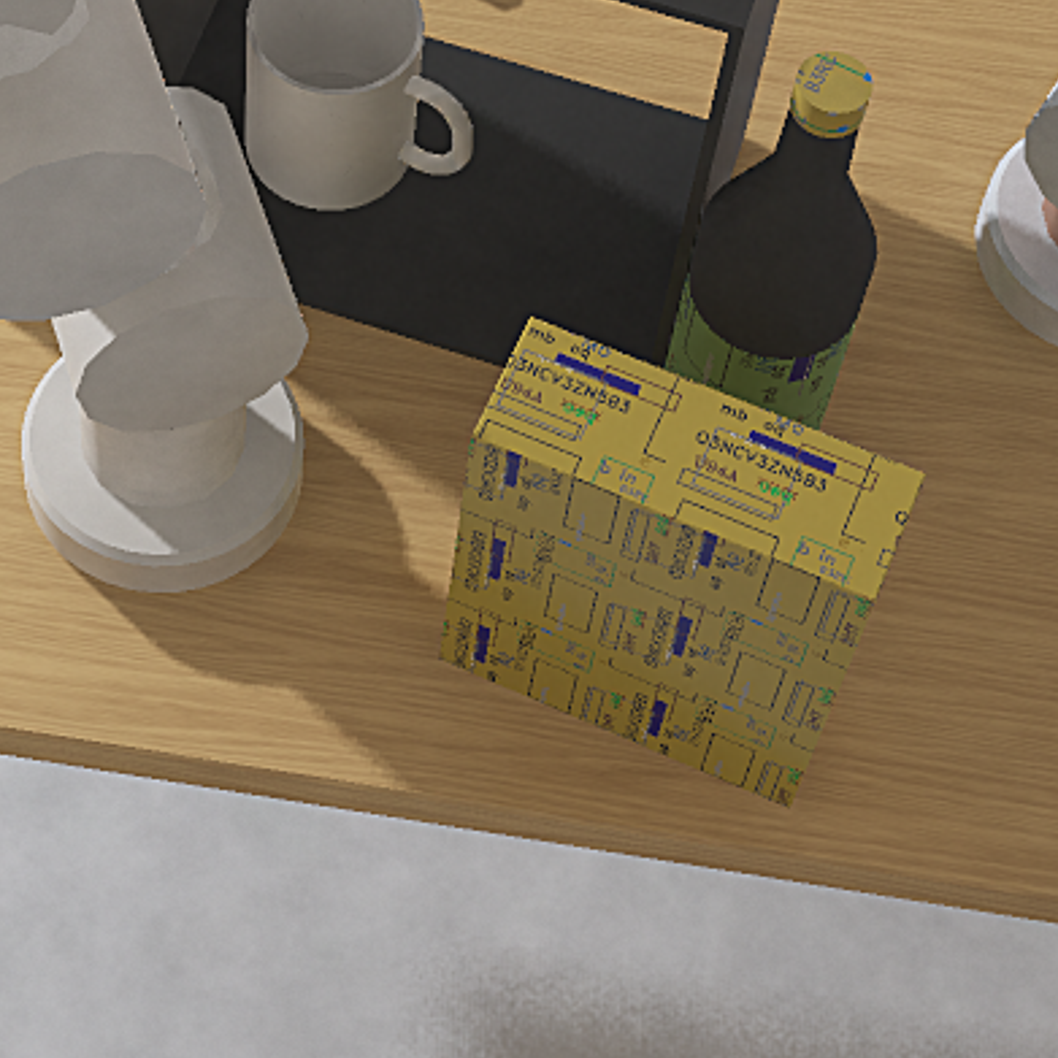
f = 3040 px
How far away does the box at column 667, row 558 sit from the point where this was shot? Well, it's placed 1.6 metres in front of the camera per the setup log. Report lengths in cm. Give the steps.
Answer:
Distance from the camera ≈ 160.0 cm (given)
So the depth is 160.0 cm.
